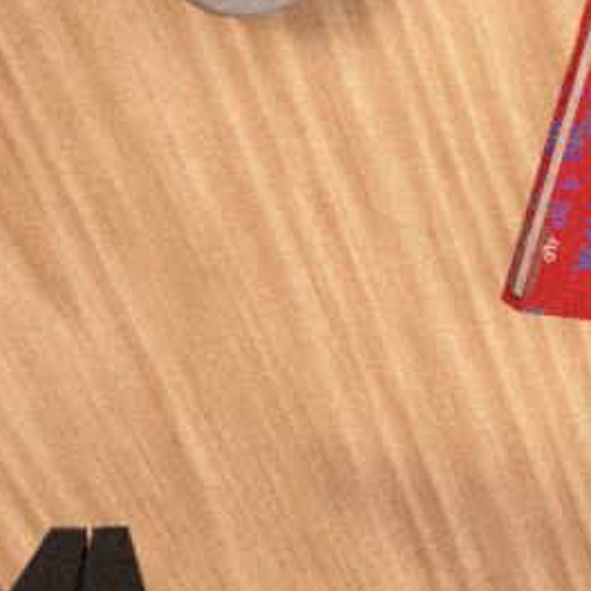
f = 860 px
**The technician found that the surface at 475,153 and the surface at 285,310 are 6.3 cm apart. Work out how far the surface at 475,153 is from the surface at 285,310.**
6.3 cm.

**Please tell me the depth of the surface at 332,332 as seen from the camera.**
24.1 cm.

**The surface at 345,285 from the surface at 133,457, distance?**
7.7 cm.

